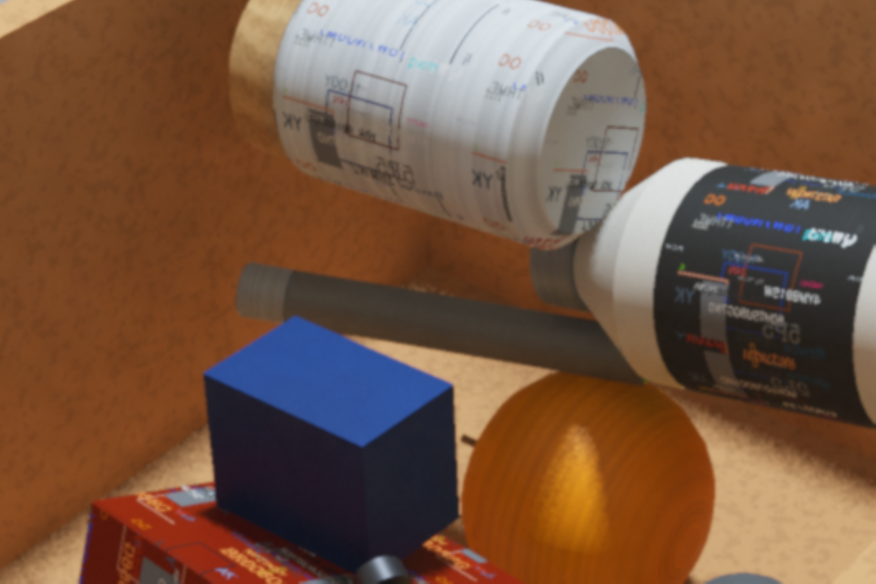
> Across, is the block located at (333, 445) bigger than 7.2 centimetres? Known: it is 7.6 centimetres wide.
Yep.
